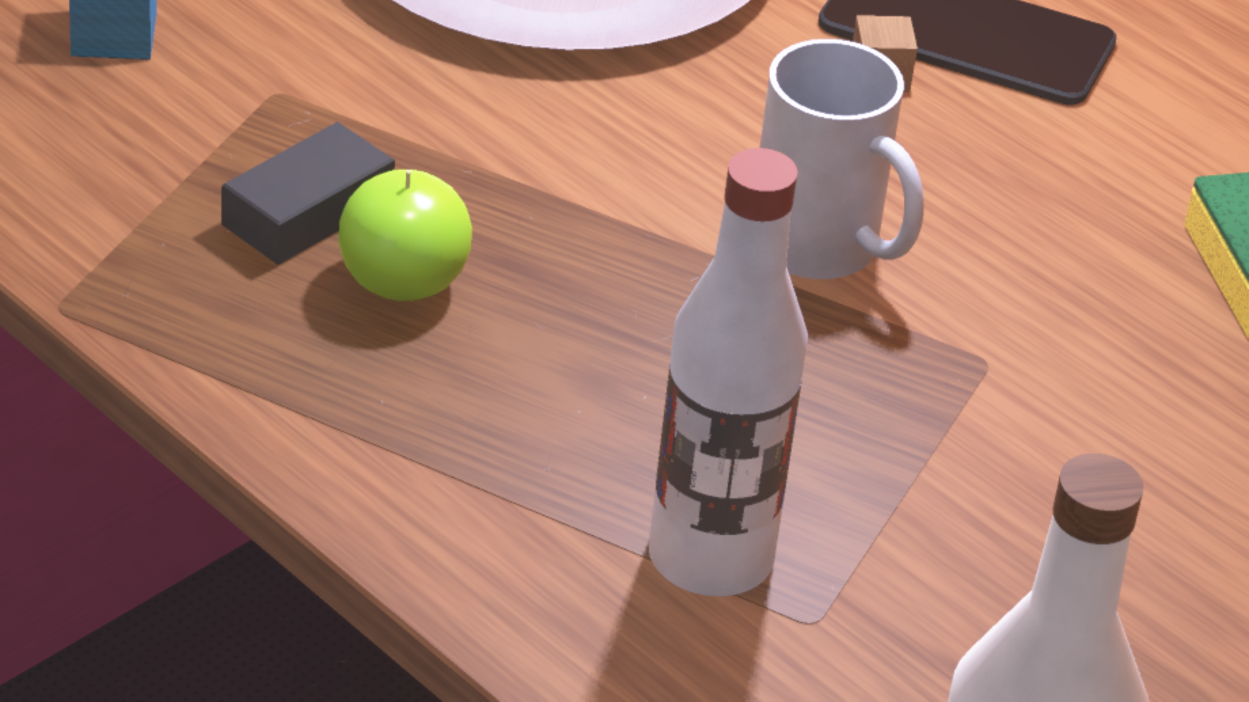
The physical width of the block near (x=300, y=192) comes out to 0.05 m.
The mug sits 1.74 m from the camera.
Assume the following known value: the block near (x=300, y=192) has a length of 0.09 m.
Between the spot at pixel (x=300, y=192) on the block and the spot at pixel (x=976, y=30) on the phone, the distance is 0.43 m.
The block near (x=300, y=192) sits 1.79 m from the camera.
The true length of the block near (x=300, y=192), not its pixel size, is 0.09 m.
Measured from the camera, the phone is 1.96 m away.
